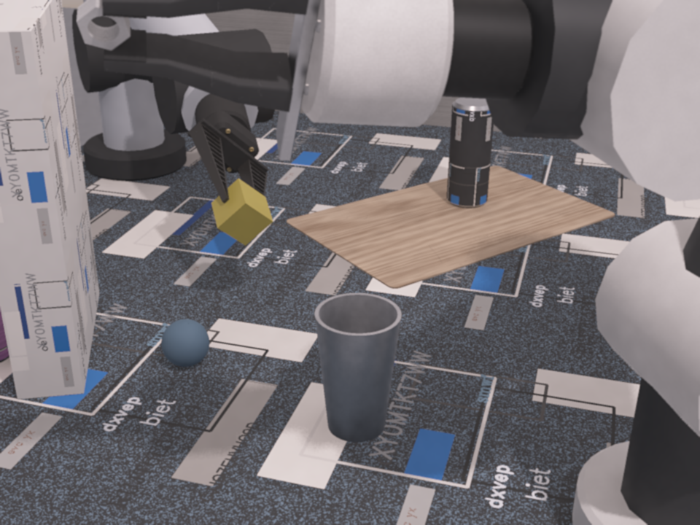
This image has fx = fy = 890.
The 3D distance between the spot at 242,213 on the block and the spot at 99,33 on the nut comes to 0.449 m.
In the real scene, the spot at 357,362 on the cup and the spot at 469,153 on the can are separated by 0.507 m, point to point.
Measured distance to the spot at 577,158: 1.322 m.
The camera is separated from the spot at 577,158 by 1.322 m.
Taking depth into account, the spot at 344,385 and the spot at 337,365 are 0.018 m apart.
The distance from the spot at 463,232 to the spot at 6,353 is 0.534 m.
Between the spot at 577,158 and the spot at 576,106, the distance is 0.959 m.
